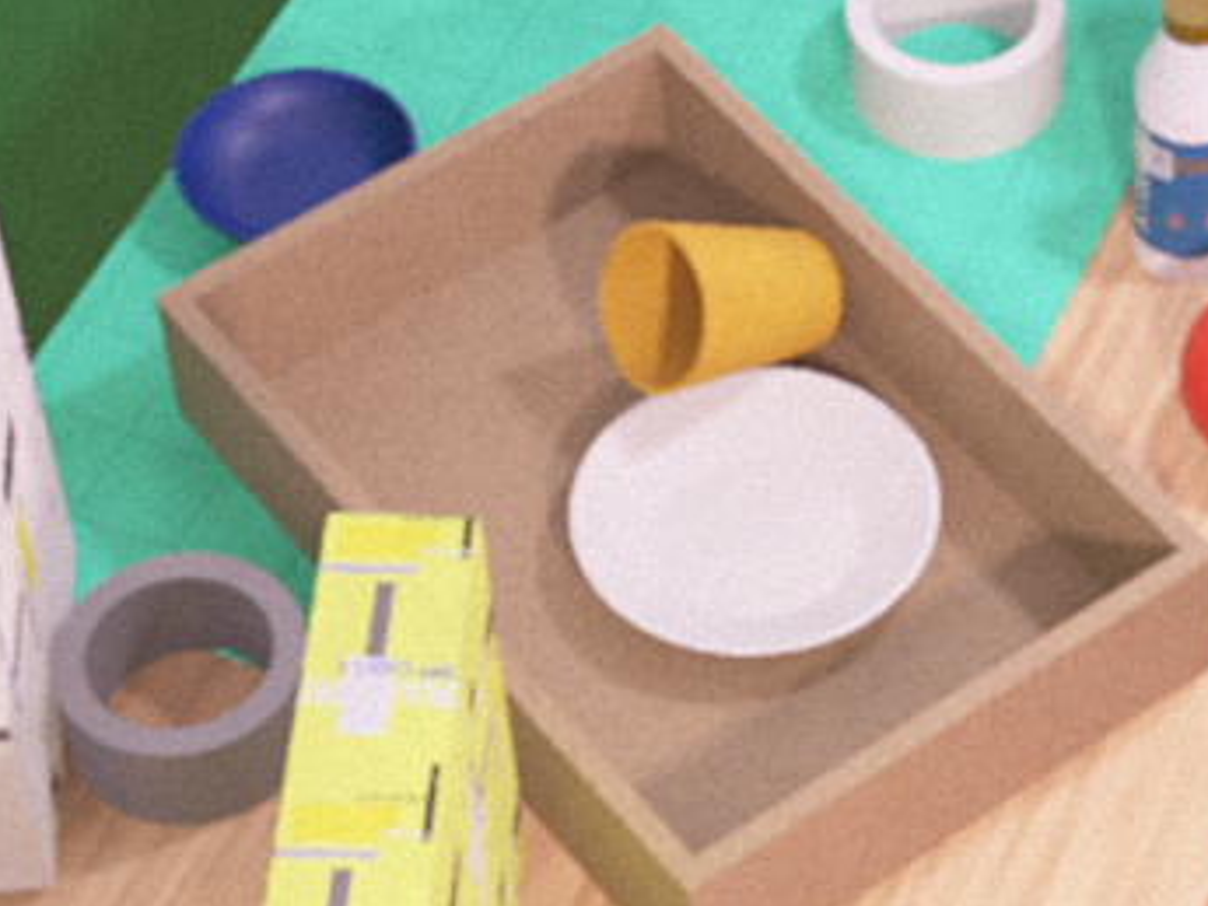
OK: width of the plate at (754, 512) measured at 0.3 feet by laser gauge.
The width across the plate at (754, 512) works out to 0.3 feet.
